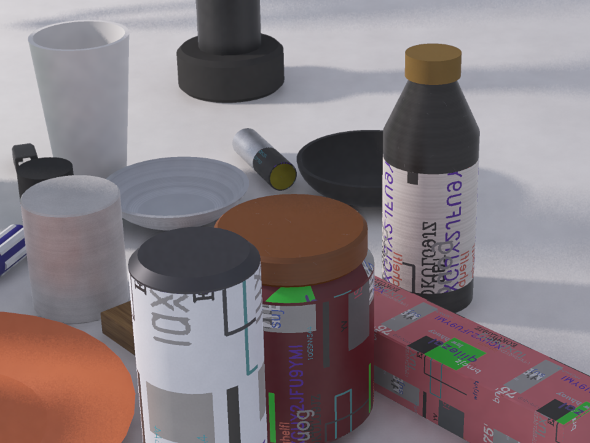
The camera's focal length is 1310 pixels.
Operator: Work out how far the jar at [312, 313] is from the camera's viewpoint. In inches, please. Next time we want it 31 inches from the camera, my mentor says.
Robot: About 23 inches.
